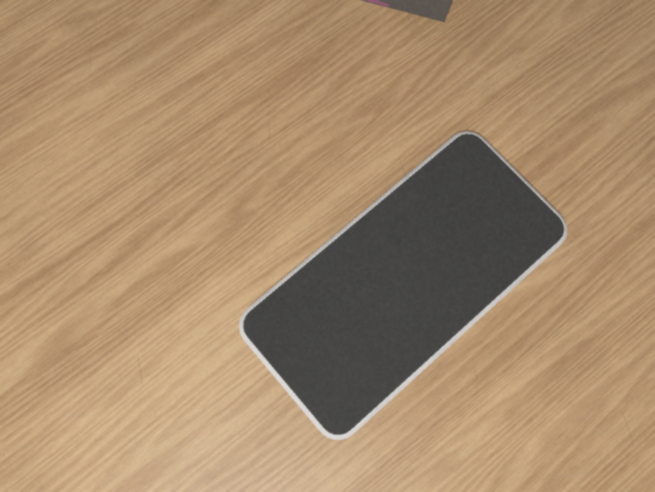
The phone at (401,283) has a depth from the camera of 0.33 m.
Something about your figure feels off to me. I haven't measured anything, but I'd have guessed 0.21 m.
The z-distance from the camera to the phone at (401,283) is 0.33 m.
